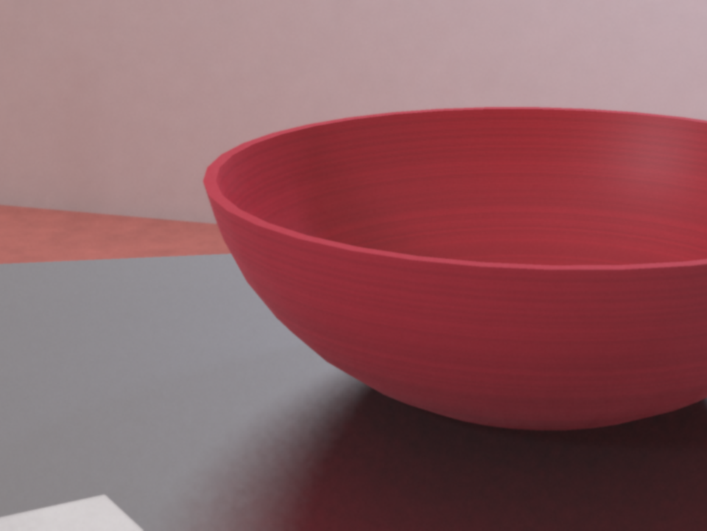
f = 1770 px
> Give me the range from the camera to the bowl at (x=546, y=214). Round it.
approx. 49 cm
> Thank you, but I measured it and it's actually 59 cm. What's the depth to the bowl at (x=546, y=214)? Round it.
59 cm
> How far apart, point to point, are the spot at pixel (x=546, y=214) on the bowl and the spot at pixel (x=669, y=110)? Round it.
approx. 334 cm
